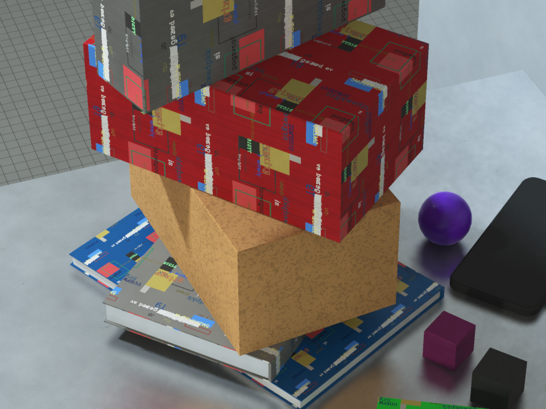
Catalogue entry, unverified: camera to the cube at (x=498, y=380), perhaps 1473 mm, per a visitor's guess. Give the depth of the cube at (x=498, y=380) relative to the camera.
1262 mm
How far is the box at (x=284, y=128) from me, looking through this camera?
1194 mm
